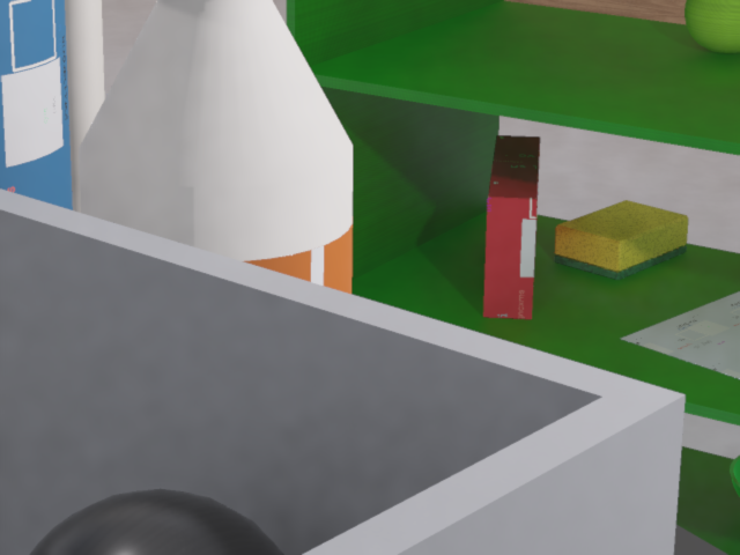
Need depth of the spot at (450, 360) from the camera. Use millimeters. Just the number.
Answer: 339
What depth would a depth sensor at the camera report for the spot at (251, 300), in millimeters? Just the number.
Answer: 367
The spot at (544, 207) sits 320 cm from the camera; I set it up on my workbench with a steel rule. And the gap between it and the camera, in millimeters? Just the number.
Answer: 3200
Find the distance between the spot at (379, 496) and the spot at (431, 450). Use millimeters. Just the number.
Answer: 19
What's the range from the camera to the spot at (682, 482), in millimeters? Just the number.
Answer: 1737
